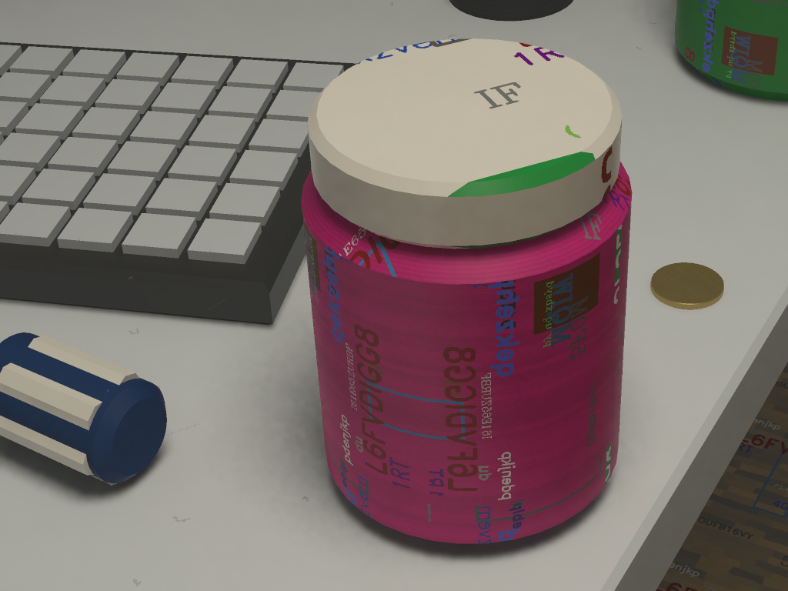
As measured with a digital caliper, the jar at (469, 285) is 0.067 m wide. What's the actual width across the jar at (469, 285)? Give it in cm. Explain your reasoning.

Real size ≈ 6.7 cm (given)
No estimate is needed, so the answer is 6.7 cm.
